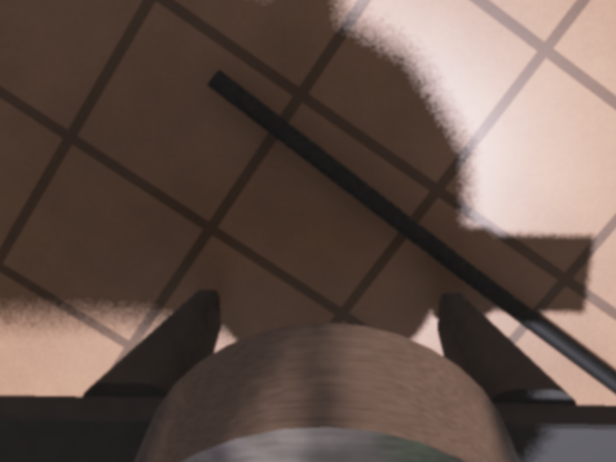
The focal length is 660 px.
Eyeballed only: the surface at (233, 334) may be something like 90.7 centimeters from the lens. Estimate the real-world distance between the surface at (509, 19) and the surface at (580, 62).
A string stretched from the surface at (509, 19) to the surface at (580, 62) would measure 1.9 centimeters.
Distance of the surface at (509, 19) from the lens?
Seen from the camera, the surface at (509, 19) lies at a depth of 14.1 centimeters.
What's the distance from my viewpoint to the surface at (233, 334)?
In camera coordinates, the surface at (233, 334) has a depth of 16.7 centimeters.
